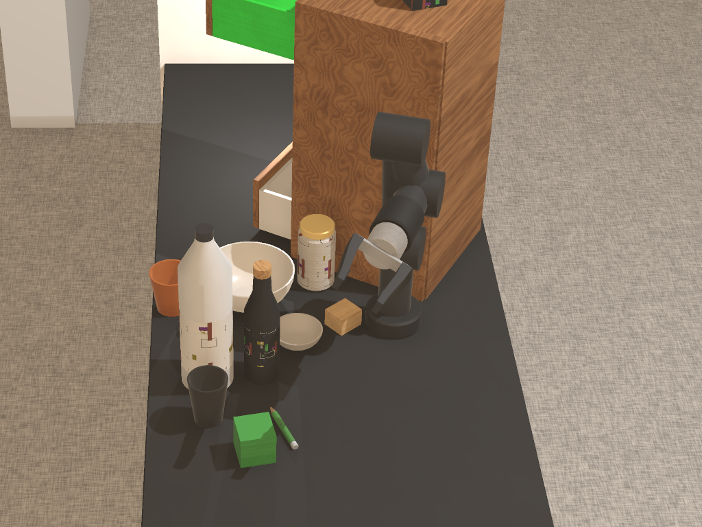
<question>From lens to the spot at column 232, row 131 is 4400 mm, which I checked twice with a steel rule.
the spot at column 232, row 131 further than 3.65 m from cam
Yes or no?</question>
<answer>yes</answer>
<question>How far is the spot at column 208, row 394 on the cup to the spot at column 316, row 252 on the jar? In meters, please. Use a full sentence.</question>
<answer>As the crow flies, the spot at column 208, row 394 on the cup to the spot at column 316, row 252 on the jar is 0.55 m.</answer>
